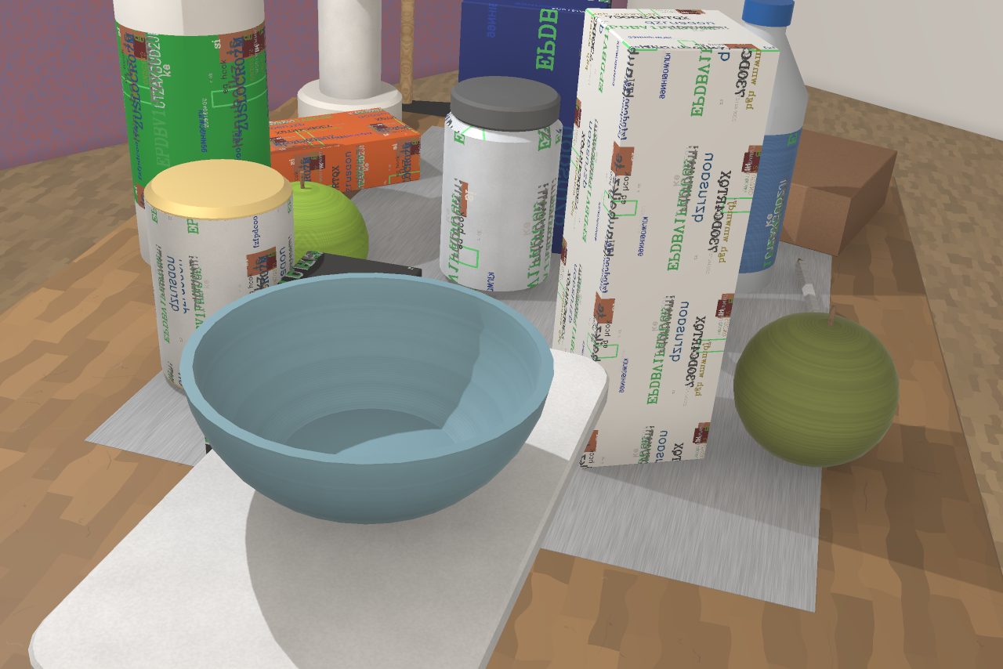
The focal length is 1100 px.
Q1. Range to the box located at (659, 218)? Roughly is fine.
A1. 49cm.

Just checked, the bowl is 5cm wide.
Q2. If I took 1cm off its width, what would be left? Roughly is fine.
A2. 4cm.

